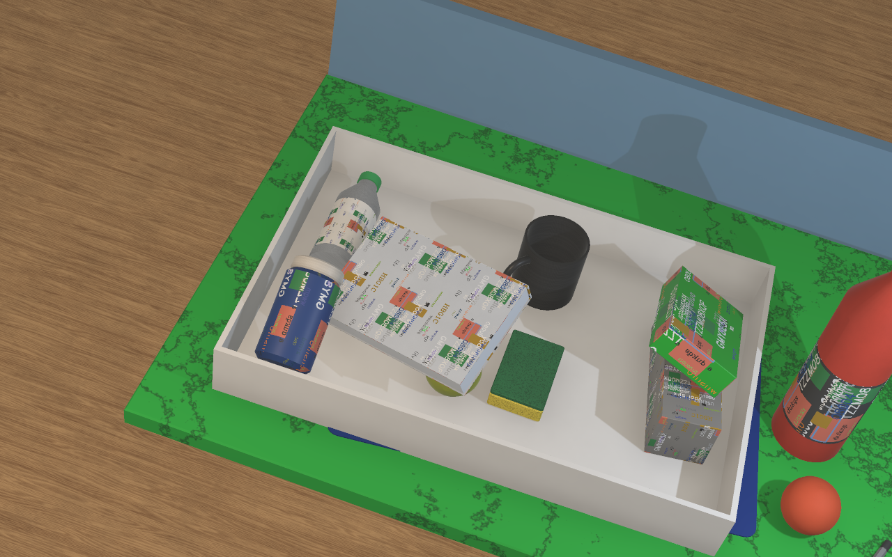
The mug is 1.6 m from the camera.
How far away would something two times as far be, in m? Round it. 3.2 m.
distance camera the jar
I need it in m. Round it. About 1.5 m.
